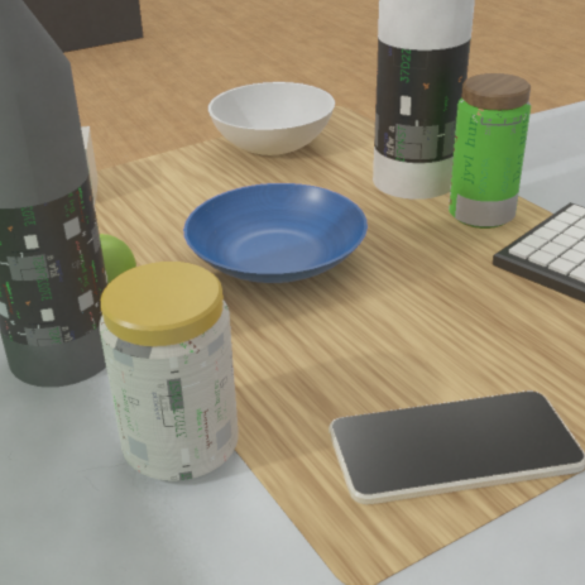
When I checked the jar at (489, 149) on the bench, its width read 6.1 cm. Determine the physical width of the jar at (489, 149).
6.1 cm
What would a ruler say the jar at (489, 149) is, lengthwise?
14.1 cm
